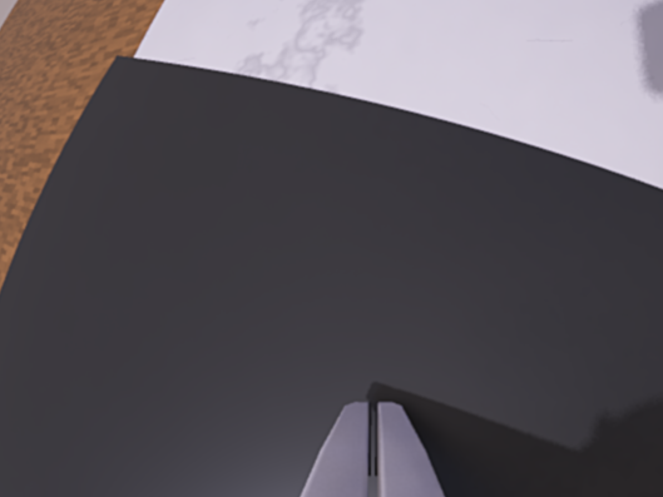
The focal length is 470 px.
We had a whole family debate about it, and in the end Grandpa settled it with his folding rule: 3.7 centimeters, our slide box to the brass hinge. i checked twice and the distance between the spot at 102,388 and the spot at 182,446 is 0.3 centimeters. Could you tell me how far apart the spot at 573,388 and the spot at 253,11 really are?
21.4 centimeters

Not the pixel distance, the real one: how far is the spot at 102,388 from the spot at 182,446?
0.3 centimeters can't be right. It looks like about 5.4 centimeters.

